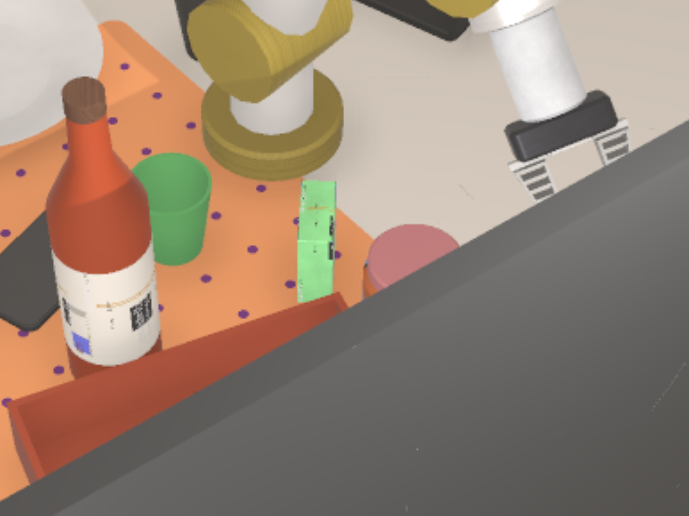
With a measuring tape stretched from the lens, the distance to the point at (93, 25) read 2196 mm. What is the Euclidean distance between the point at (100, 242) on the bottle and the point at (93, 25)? A string stretched from the point at (100, 242) on the bottle to the point at (93, 25) would measure 544 mm.
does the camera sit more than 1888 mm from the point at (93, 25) yep
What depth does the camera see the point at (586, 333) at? The z-distance from the camera to the point at (586, 333) is 1287 mm.
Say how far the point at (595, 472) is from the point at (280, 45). The segment joining the point at (595, 472) and the point at (280, 45) has a length of 666 mm.
